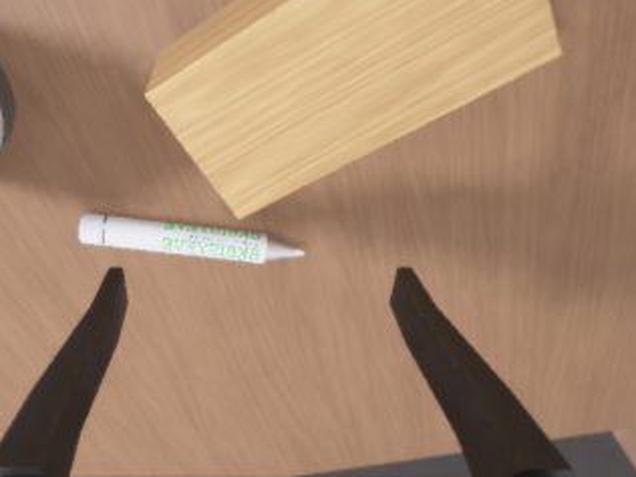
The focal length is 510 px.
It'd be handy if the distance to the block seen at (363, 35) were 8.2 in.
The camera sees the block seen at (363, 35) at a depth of 6.1 in.
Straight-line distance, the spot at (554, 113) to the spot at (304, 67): 5 in.
